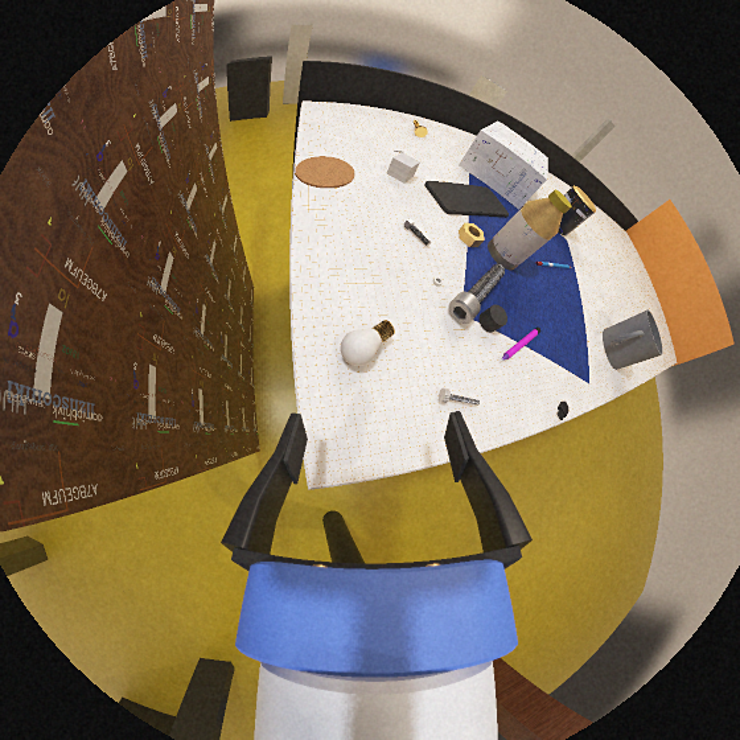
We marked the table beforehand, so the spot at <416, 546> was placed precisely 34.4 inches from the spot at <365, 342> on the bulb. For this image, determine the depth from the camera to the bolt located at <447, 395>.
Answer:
Roughly 6.7 inches
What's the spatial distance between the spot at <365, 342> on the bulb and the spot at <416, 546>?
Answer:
34.4 inches
